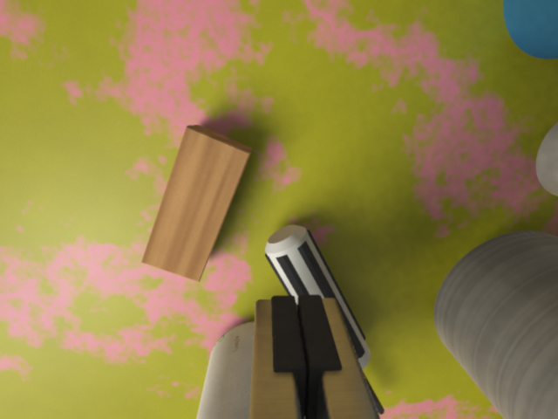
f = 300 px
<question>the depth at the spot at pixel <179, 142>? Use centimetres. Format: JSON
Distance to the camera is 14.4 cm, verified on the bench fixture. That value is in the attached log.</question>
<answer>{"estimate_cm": 14.4}</answer>
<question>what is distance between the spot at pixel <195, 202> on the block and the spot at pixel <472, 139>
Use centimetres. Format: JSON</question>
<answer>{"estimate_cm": 14}</answer>
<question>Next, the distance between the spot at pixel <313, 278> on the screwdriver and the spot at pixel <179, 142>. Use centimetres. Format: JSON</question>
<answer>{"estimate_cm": 9.2}</answer>
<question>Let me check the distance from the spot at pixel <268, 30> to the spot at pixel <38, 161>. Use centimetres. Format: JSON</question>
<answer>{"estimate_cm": 12.5}</answer>
